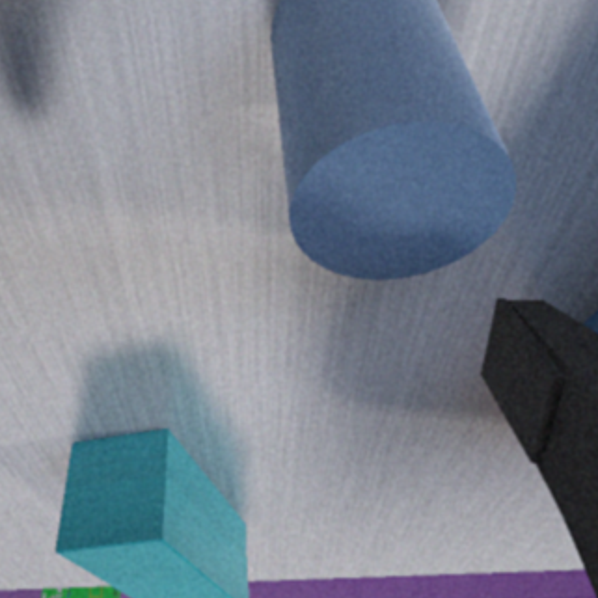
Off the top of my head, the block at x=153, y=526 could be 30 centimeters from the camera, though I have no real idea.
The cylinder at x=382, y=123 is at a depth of 7.4 centimeters.
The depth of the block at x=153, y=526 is 21.4 centimeters.
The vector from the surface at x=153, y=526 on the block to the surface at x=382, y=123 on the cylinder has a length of 17.8 centimeters.
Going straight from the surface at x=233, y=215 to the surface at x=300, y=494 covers 18.3 centimeters.
